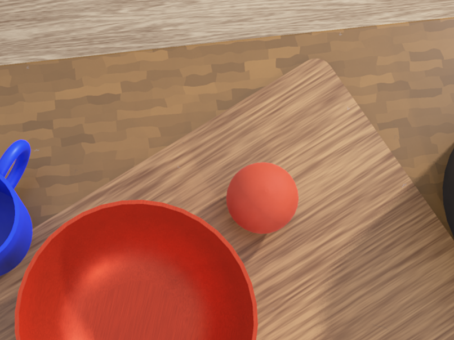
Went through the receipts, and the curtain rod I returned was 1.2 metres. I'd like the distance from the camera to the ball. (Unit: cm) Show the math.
Real size ~ 5.5 cm
Edge pixels: (232, 178), (291, 217)
Apparent size = sqrt((291 - 232)**2 + (217 - 178)**2) = 71 px
Focal length ~ 910 px
Depth = focal length * real size / apparent size = 910 * 5.5 / 71 = 70.5 cm
